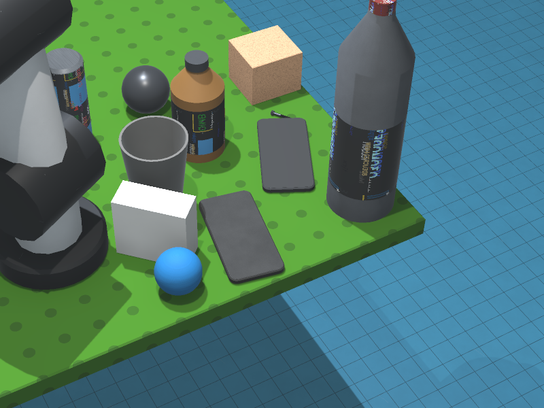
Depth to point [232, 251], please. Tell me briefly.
The distance from the camera to point [232, 251] is 1.31 metres.
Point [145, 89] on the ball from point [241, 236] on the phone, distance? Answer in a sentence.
The 3D distance between point [145, 89] on the ball and point [241, 236] on the phone comes to 0.27 metres.
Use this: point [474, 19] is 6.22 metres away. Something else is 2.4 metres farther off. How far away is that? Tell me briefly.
It works out to 8.62 metres.
